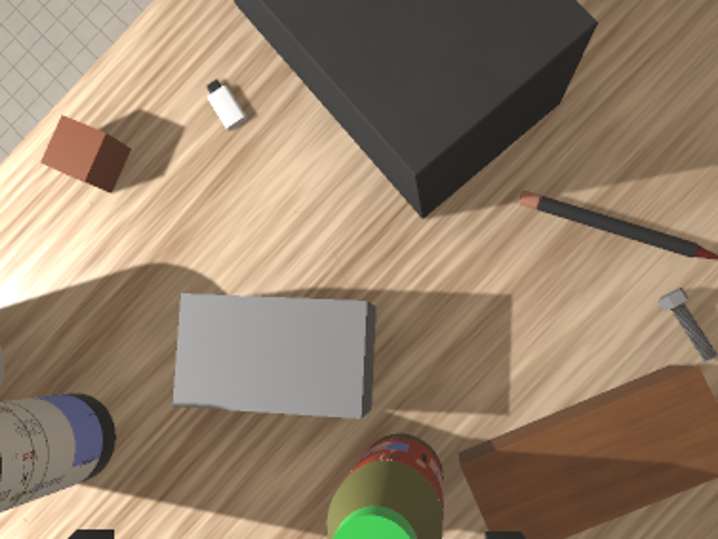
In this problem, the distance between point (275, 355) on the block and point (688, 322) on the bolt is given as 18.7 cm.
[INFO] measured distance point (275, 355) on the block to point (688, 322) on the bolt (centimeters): 18.7
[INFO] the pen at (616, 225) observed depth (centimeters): 30.3
